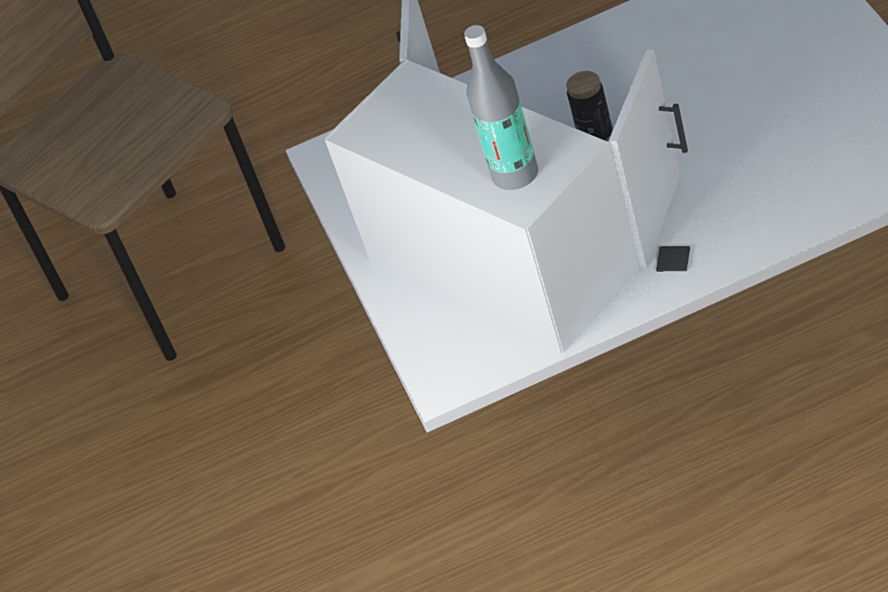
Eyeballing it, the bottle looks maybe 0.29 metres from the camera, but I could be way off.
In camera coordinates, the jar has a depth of 3.87 metres.
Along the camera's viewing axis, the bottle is 3.37 metres out.
